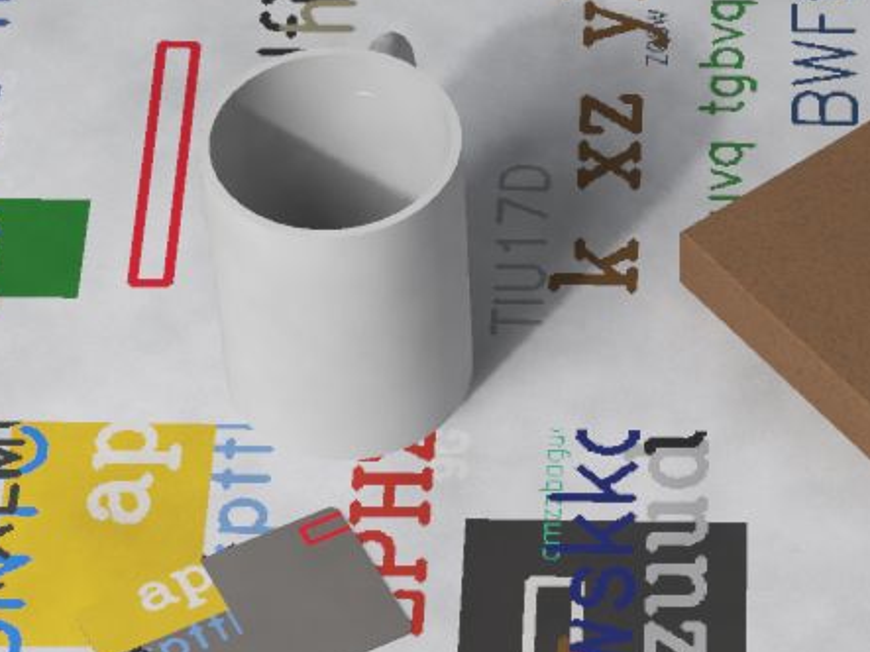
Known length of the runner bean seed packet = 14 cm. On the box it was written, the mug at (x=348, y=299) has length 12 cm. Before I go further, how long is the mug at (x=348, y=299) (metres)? 0.12 m
